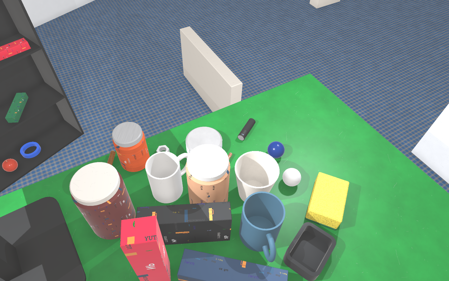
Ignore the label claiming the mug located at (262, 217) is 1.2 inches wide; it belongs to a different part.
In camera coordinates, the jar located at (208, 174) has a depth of 21.8 inches.
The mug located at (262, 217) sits 25.8 inches from the camera.
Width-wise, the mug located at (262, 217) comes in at 2.7 inches.
